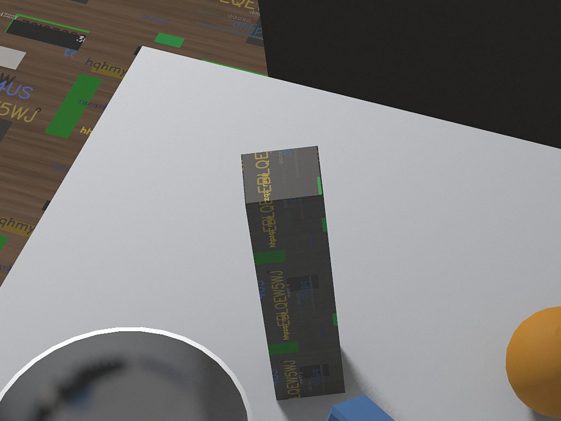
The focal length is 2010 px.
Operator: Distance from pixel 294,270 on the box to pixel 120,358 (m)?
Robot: 0.155m
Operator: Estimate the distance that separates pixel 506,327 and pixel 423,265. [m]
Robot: 0.073m
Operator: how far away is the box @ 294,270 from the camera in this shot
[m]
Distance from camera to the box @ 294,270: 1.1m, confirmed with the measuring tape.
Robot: 1.1m
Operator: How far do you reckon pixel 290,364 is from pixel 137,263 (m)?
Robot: 0.151m
